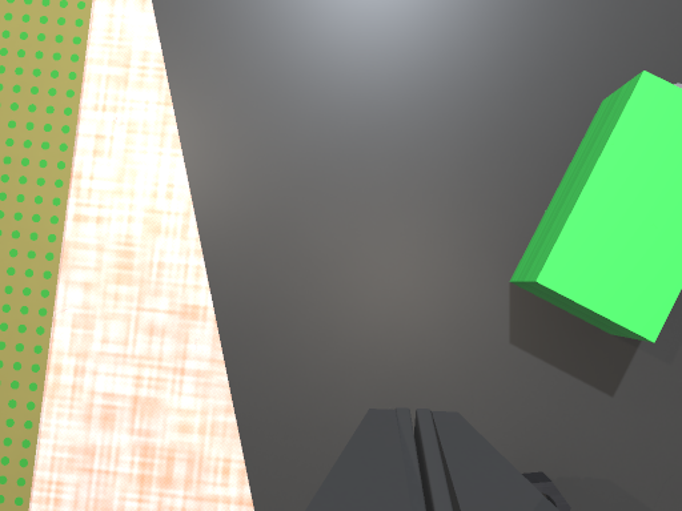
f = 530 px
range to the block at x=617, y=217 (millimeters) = 144
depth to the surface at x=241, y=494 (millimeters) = 167
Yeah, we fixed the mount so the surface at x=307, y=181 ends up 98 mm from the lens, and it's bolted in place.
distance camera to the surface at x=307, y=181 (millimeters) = 98
